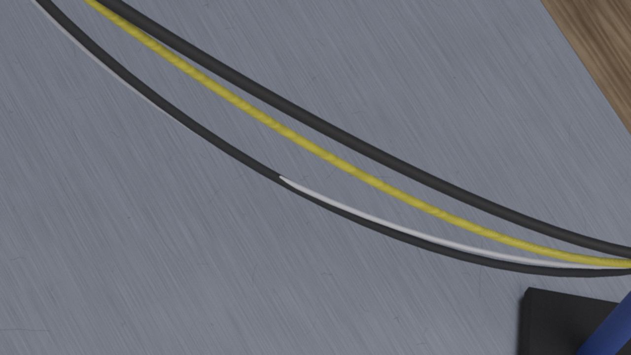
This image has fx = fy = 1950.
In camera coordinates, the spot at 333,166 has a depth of 1.43m.
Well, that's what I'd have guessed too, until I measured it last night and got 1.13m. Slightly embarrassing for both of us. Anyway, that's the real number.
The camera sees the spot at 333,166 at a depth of 1.13m.
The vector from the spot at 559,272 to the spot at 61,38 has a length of 0.33m.
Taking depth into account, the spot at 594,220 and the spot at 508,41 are 0.13m apart.
